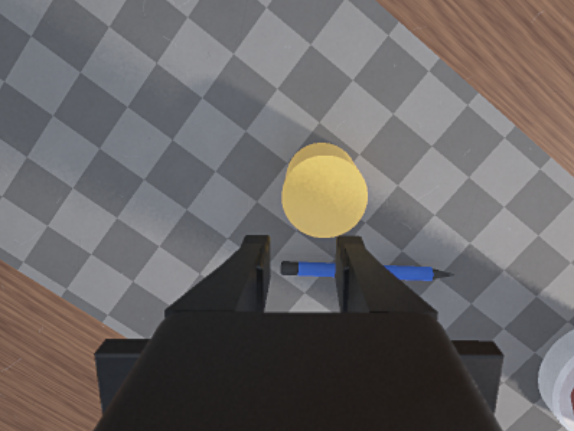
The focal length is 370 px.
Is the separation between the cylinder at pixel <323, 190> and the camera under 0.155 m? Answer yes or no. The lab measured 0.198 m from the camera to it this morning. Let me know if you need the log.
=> no
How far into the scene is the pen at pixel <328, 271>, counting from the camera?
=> around 0.256 m
